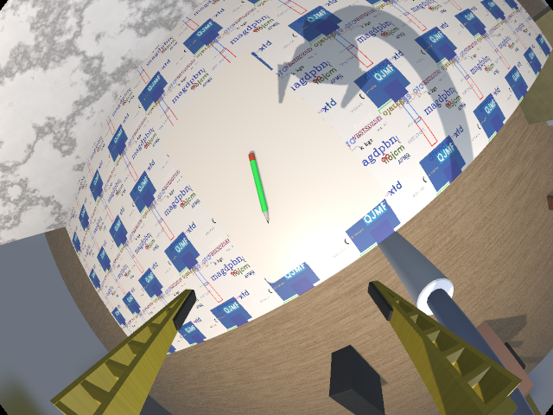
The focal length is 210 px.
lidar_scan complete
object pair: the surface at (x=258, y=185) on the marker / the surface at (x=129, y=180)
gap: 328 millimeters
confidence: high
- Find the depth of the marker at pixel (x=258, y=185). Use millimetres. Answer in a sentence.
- That's 326 millimeters.
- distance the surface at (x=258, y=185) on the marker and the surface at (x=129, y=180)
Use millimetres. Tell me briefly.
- 328 millimeters, going by the figure you gave.
